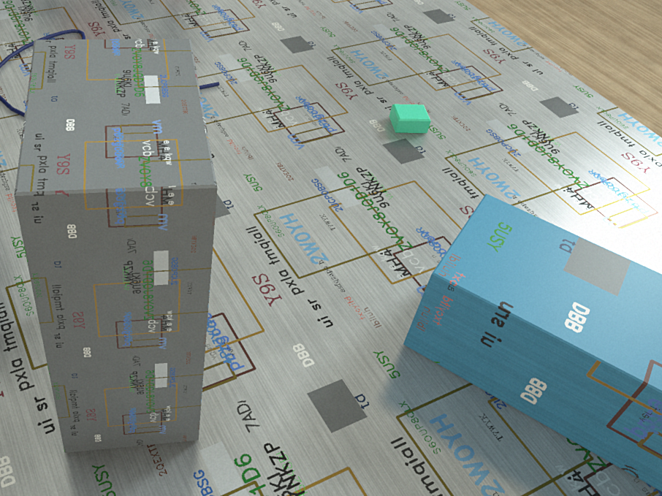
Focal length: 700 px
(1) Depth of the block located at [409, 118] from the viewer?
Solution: about 512 mm
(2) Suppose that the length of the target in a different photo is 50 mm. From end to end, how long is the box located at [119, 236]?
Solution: about 182 mm
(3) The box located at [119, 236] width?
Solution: about 62 mm
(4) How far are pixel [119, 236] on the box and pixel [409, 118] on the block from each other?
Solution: about 336 mm
